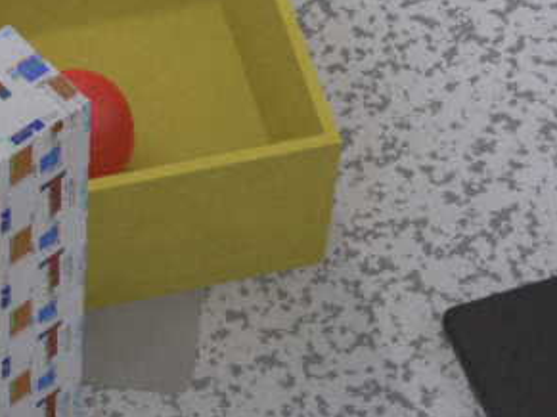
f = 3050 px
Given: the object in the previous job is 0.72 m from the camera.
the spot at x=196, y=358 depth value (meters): 1.75
